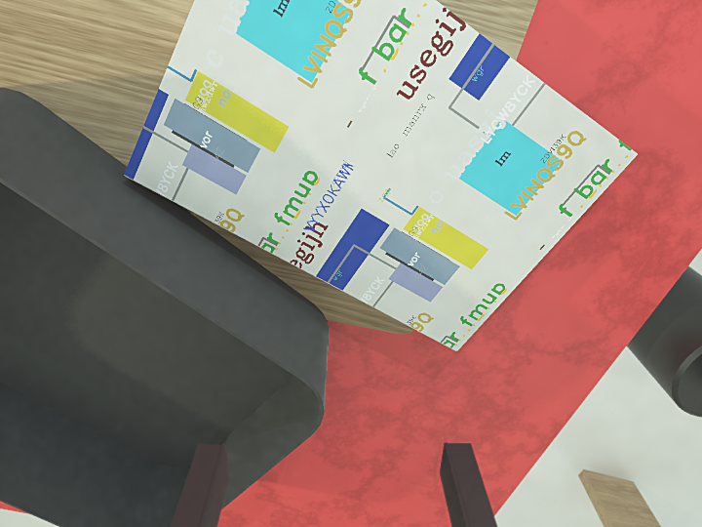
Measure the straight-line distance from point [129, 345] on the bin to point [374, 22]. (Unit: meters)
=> 0.289 m
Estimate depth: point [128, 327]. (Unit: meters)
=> 0.348 m
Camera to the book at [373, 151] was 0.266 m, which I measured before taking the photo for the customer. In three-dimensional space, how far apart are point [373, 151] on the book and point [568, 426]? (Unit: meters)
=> 1.683 m
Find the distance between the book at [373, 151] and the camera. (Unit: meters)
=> 0.266 m
